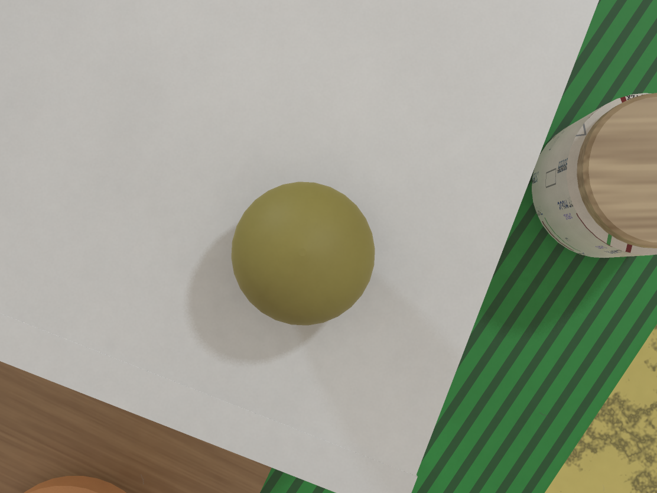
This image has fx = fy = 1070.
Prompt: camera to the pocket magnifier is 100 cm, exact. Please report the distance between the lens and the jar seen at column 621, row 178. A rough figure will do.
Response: Around 47 cm.

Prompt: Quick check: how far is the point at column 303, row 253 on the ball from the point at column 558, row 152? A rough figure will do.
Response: Around 27 cm.

